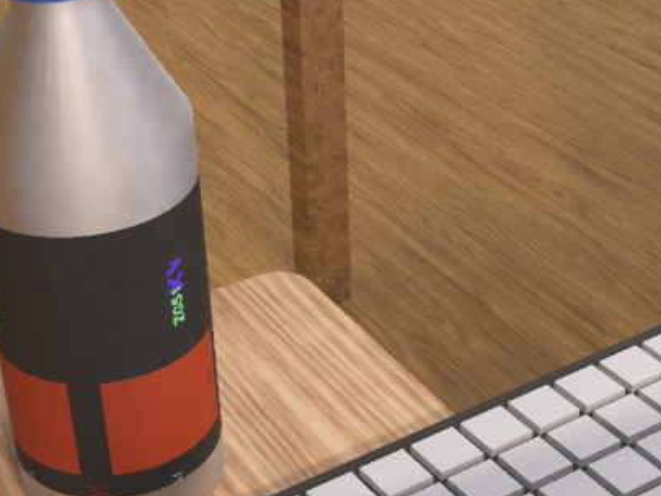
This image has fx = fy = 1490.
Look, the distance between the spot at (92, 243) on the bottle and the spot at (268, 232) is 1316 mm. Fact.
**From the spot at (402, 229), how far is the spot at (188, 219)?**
1303 mm.

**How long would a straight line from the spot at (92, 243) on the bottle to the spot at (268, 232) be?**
1316 mm.

